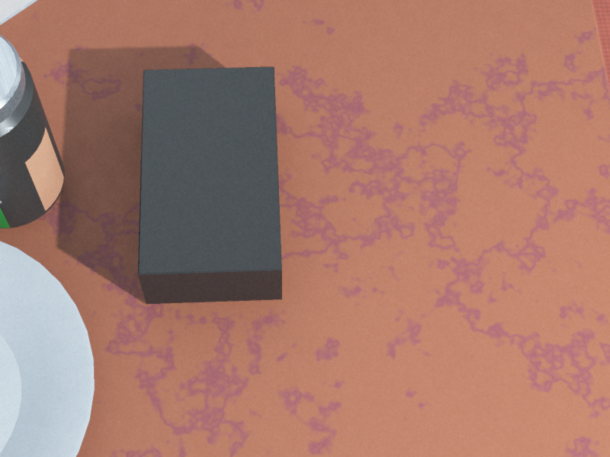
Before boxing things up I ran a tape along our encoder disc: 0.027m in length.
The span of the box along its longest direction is 0.146m.
